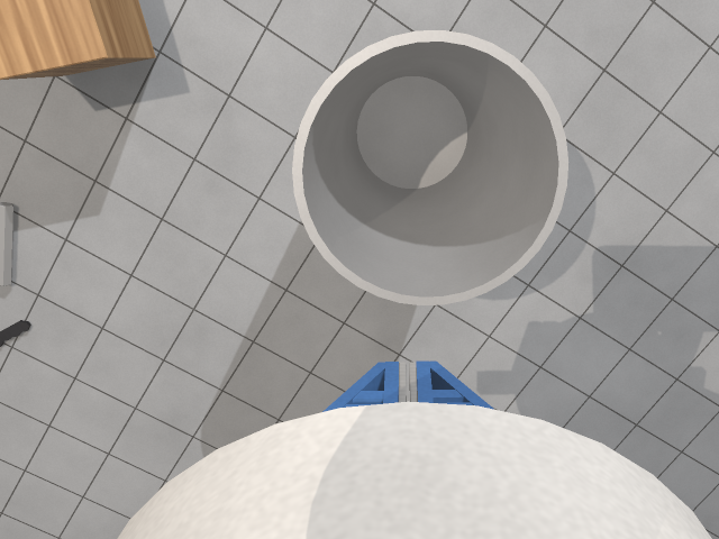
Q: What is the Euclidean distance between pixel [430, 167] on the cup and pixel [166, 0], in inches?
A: Approximately 5.5 in
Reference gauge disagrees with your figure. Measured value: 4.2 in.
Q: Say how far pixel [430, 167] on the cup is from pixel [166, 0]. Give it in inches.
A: 4.2 in
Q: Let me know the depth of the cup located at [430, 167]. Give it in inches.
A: Approximately 8.8 in
